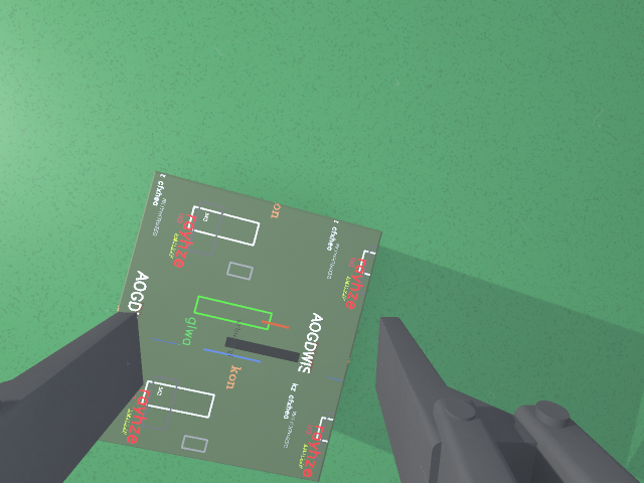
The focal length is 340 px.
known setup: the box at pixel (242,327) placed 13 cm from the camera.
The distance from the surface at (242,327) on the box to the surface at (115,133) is 15.3 cm.
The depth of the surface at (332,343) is 13.3 cm.
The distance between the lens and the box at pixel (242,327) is 13 cm.
